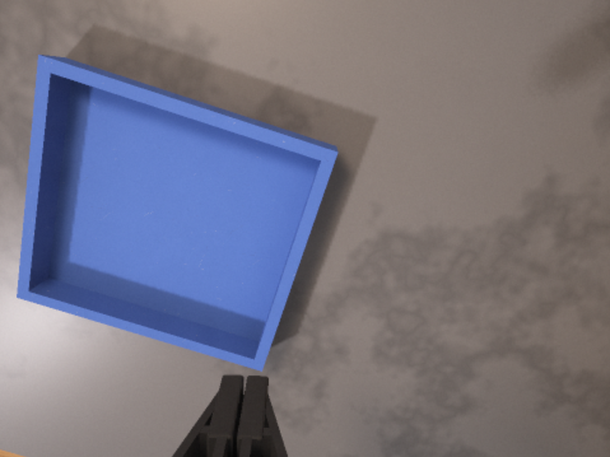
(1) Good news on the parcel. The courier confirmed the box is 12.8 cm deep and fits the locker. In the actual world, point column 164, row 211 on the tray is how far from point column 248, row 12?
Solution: 11 cm
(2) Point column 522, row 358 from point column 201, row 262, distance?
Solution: 19.8 cm
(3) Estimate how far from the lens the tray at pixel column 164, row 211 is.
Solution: 22.5 cm
